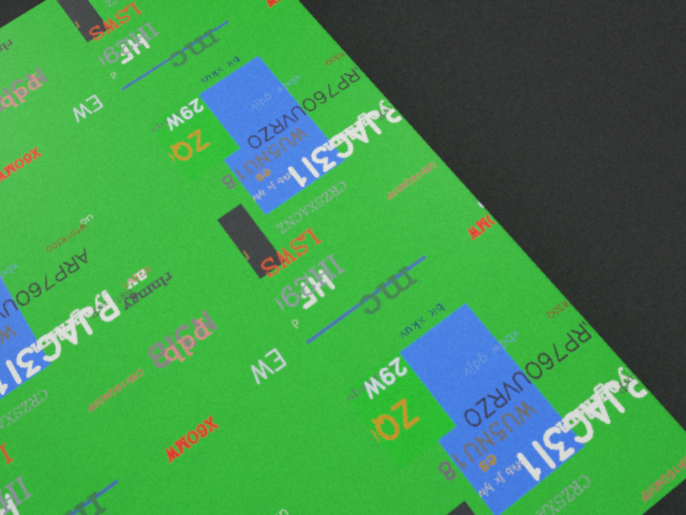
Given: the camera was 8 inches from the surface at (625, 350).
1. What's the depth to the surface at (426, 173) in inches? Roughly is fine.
~8 inches
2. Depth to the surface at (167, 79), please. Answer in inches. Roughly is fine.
~8 inches
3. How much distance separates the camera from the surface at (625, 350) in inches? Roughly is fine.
8 inches
